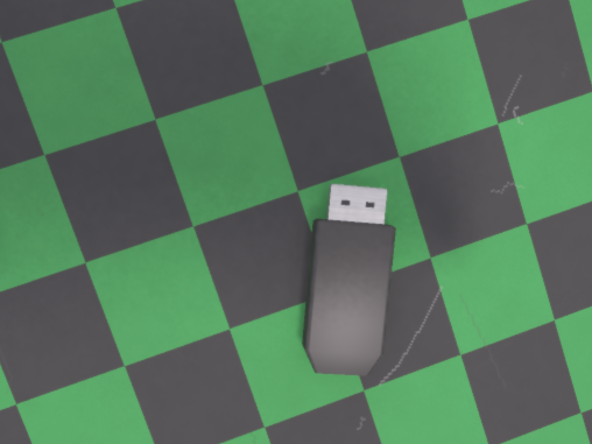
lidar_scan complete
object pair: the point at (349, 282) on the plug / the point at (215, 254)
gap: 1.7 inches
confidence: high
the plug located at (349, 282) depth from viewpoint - 8.5 inches
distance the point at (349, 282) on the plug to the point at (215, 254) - 1.7 inches
